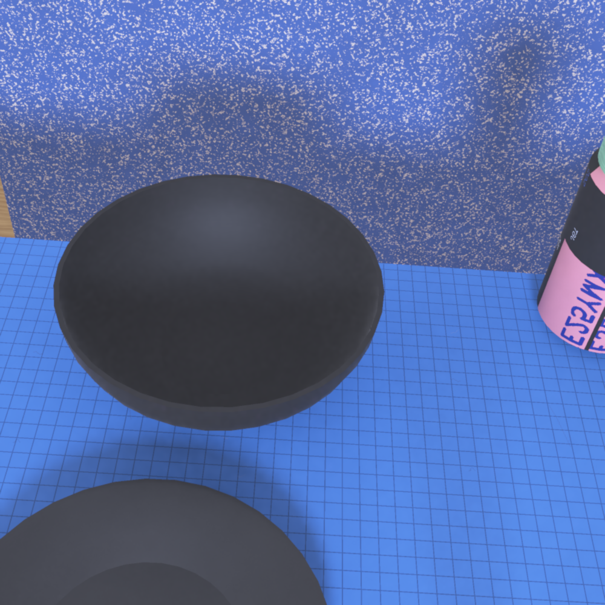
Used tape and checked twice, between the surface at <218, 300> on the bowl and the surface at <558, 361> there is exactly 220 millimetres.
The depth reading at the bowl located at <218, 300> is 556 millimetres.
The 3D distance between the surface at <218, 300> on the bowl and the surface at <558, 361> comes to 220 millimetres.
